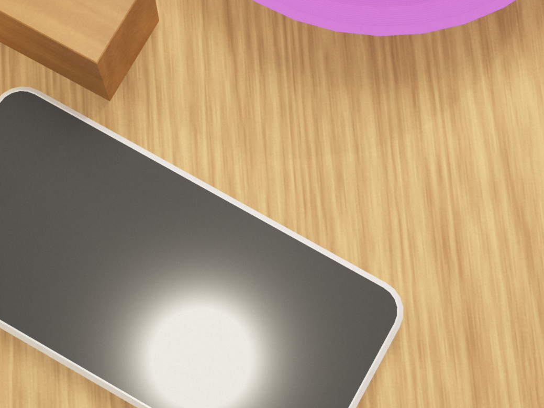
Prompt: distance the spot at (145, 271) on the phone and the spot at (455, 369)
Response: 10 cm

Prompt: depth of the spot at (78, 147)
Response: 38 cm

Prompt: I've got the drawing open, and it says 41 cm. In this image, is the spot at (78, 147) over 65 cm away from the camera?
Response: No

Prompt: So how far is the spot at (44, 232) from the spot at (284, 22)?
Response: 11 cm

